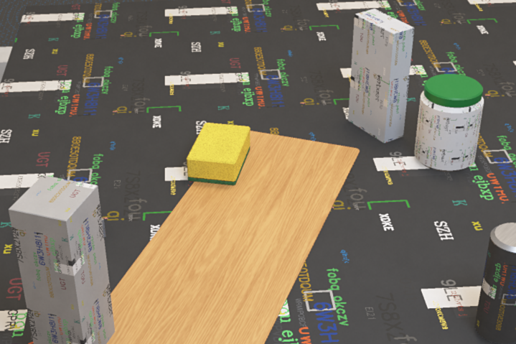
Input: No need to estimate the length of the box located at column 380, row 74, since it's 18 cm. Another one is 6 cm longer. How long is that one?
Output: 24 cm
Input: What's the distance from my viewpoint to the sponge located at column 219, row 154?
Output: 126 cm
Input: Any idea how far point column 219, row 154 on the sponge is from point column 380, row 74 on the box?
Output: 26 cm
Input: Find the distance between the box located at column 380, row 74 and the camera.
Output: 130 cm
